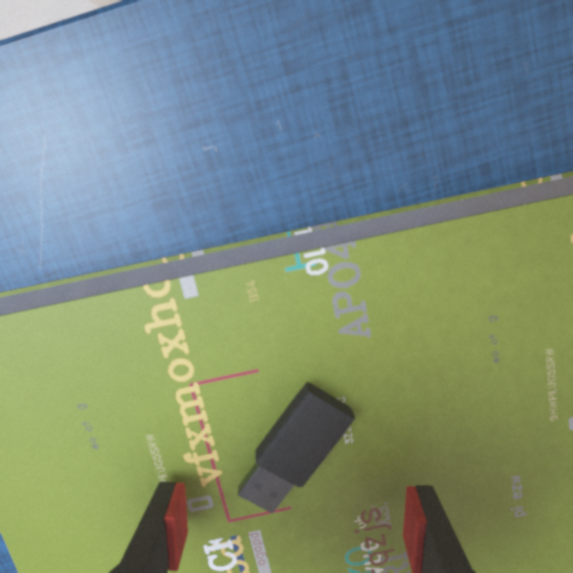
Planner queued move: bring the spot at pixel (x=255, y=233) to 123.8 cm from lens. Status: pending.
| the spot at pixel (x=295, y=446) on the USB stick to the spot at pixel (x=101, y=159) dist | 10 cm |
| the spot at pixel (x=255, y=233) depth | 16.7 cm |
